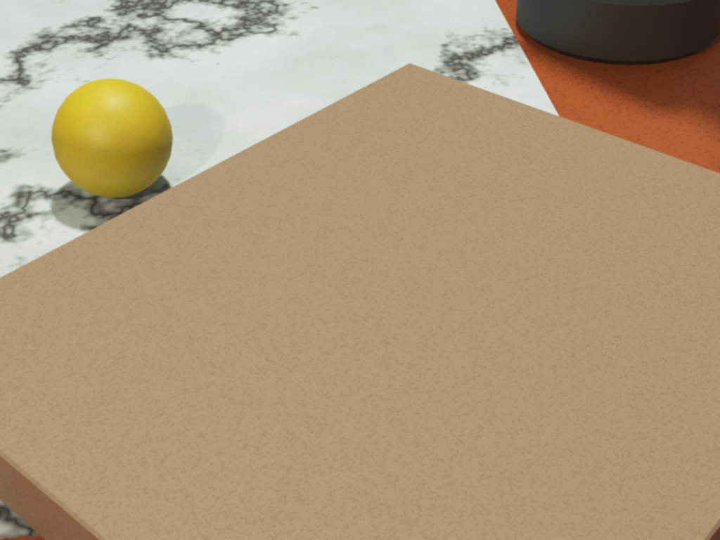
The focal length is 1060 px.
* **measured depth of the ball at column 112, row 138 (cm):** 38.1
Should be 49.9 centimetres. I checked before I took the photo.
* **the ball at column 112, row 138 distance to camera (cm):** 49.9
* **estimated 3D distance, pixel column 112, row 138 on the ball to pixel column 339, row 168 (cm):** 10.8
